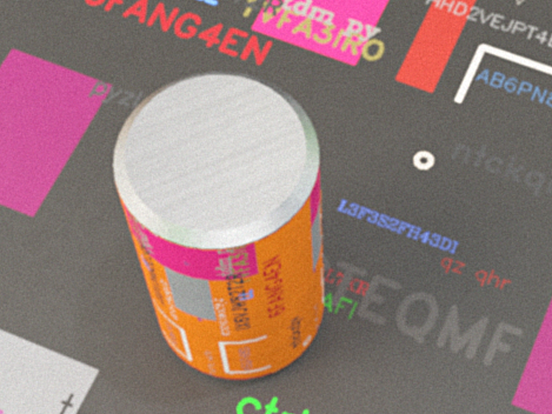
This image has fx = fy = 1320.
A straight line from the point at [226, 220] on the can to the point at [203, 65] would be 19cm long.
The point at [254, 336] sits 48cm from the camera.
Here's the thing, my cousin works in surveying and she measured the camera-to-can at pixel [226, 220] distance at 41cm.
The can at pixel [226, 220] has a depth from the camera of 41cm.
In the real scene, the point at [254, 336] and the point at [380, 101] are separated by 14cm, point to point.
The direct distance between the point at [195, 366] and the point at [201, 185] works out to 12cm.
